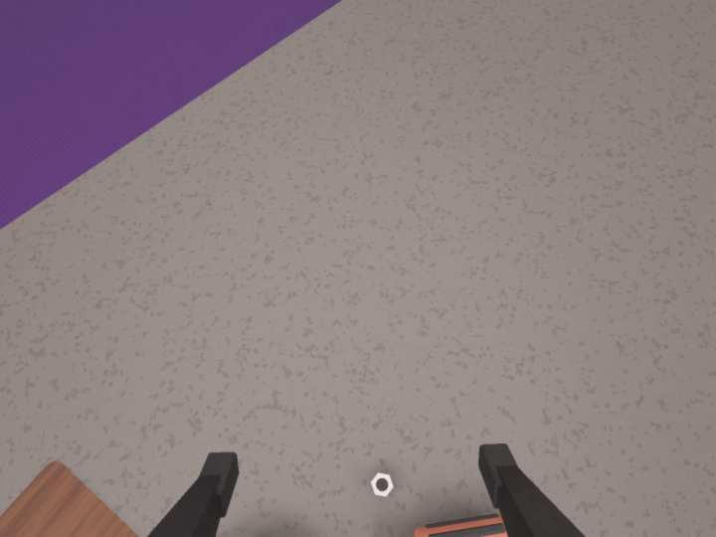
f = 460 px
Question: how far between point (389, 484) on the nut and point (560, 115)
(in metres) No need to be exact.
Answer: 0.47

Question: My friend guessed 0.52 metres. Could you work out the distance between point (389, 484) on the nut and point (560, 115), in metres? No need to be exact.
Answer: 0.47

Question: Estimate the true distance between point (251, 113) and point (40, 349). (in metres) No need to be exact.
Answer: 0.36

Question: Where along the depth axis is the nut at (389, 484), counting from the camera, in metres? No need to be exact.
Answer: 0.37

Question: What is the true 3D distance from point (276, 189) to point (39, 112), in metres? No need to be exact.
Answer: 1.47

